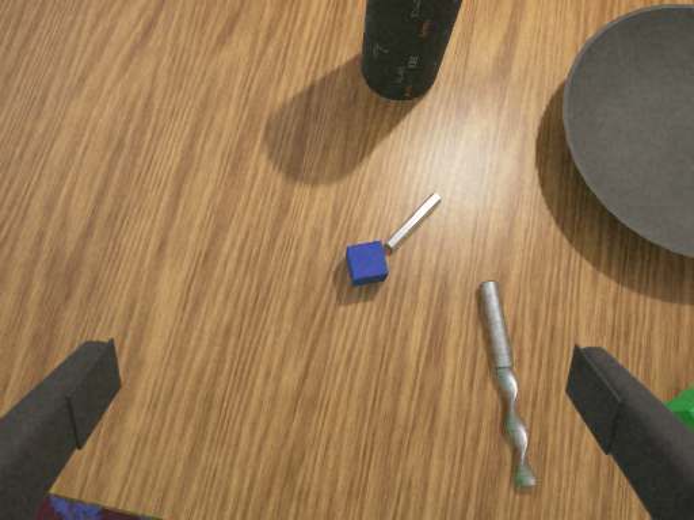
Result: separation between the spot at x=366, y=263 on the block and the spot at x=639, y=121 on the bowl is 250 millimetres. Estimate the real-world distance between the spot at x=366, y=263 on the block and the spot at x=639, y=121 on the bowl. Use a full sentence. As the crow flies, the spot at x=366, y=263 on the block to the spot at x=639, y=121 on the bowl is 250 millimetres.
